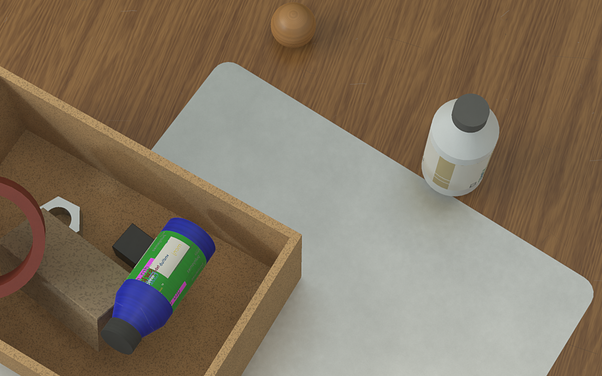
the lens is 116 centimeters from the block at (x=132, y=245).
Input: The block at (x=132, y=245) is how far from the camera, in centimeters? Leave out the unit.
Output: 116
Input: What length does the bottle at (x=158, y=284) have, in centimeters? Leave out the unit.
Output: 13
